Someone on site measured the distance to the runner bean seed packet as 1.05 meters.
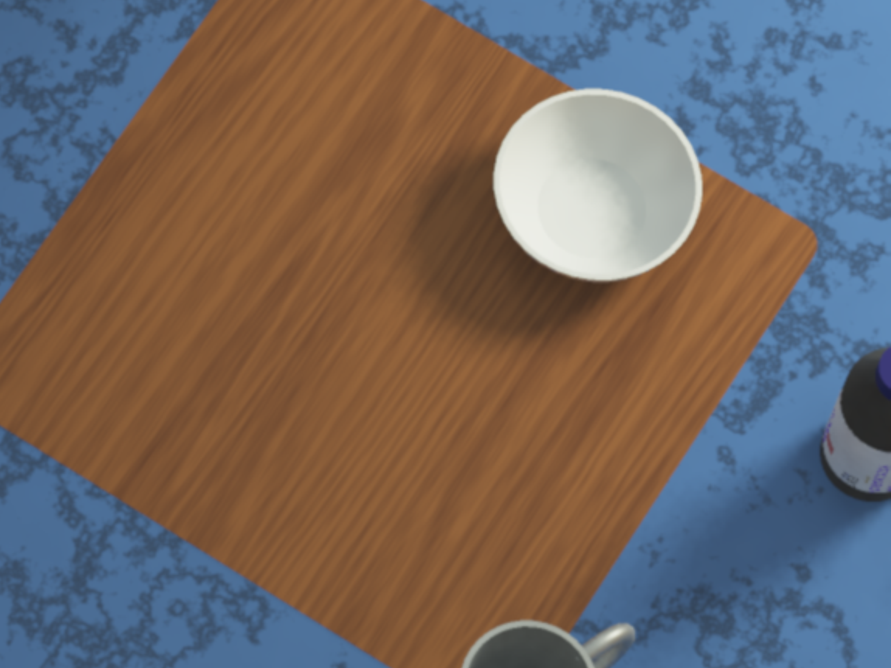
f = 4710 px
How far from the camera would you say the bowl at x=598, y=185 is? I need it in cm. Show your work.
Actual span ≈ 11.2 cm
Edges: (495, 185), (700, 185)
Span in pixels = 700 − 495 = 205 px
Depth = focal length × actual span / span in pixels = 4710 × 11.2 / 205 = 257.3 cm
